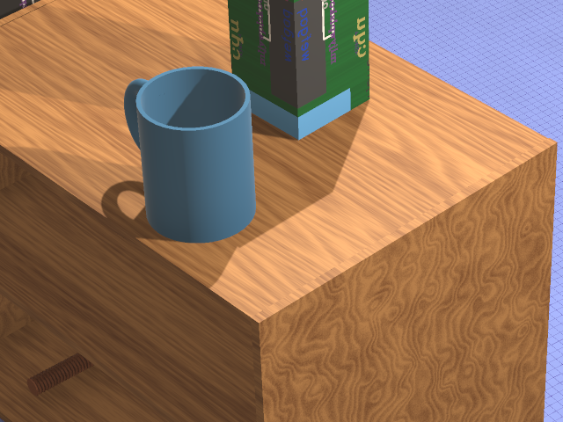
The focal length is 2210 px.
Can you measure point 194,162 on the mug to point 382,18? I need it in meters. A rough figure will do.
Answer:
Approximately 0.8 meters
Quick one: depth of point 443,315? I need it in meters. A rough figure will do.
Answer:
Approximately 1.5 meters
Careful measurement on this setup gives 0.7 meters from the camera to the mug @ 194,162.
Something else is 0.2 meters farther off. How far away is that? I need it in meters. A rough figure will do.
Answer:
0.9 meters
